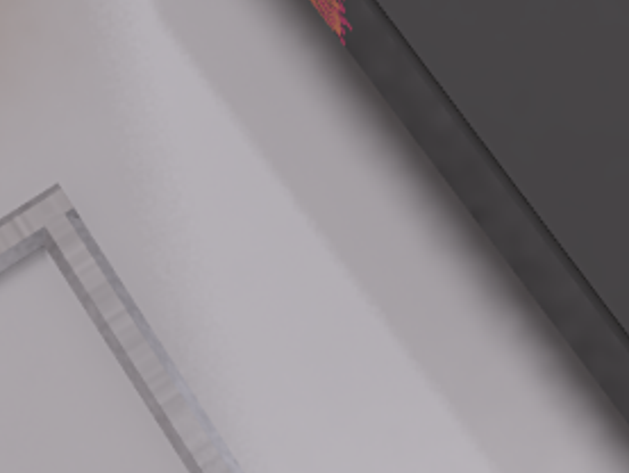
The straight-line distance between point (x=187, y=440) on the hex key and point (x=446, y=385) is 3.2 cm.
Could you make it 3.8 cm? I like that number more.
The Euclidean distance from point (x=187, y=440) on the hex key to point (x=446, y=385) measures 3.2 cm.
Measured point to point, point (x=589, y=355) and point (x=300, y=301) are 3.6 cm apart.
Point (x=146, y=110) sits 36.1 cm from the camera.
